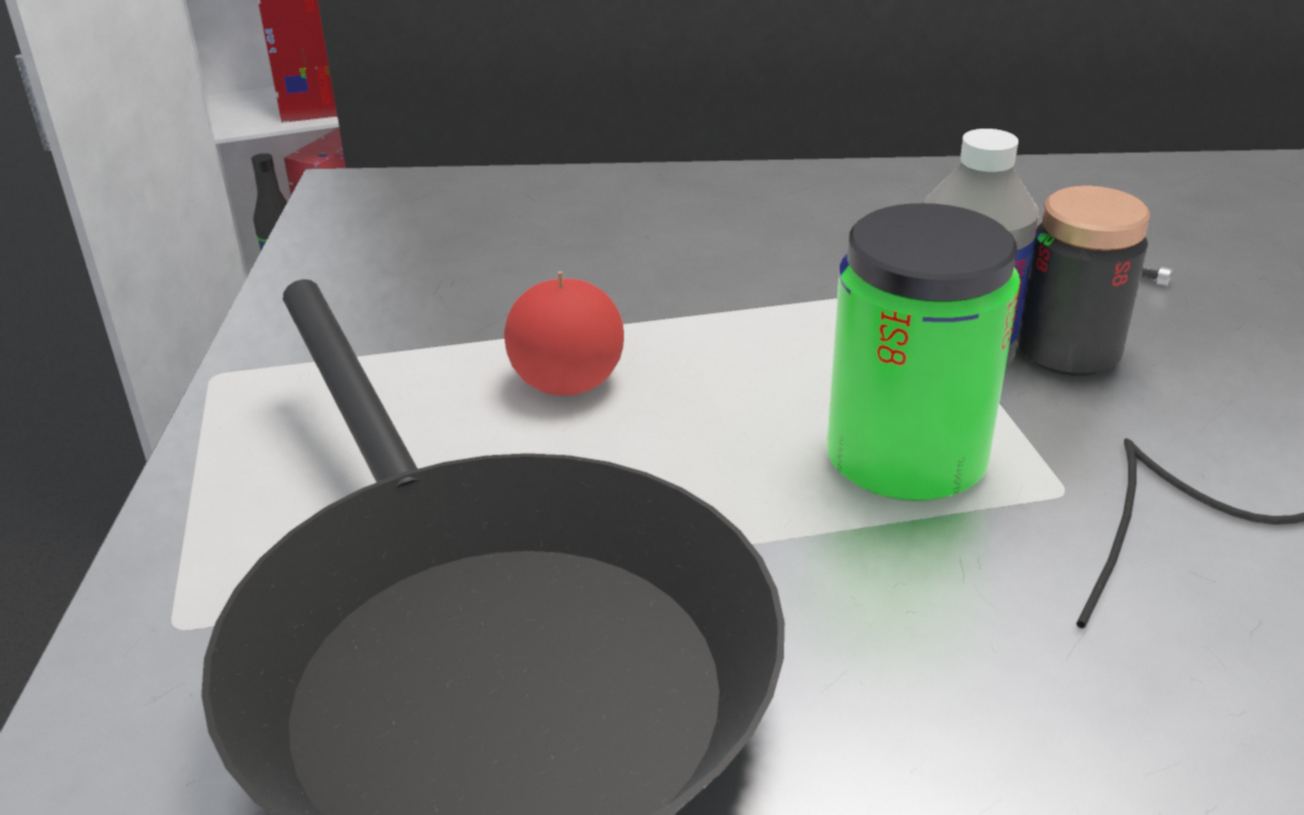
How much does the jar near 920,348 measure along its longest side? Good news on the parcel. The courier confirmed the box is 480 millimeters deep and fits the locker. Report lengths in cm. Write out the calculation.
Depth ≈ 64.3 cm
Edges: (892, 497), (941, 204)
Size in the image = √((941 − 892)² + (497 − 204)²) = 297 px
Focal length ≈ 1250 px
True size = depth × size in the image / focal length = 64.3 × 297 / 1250 = 15.3 cm
